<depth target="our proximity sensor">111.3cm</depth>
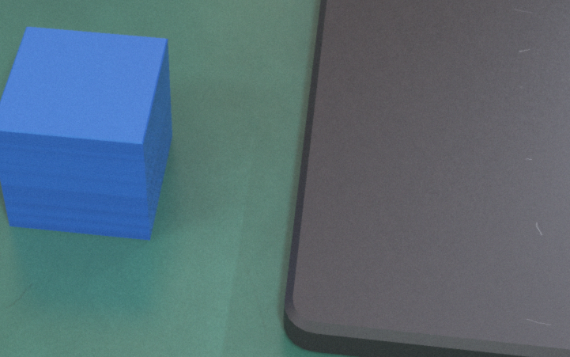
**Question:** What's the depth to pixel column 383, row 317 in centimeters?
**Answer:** 30.3cm

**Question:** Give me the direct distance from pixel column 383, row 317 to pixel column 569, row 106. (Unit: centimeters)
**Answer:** 9.3cm

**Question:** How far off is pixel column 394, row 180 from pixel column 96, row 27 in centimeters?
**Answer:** 11.5cm

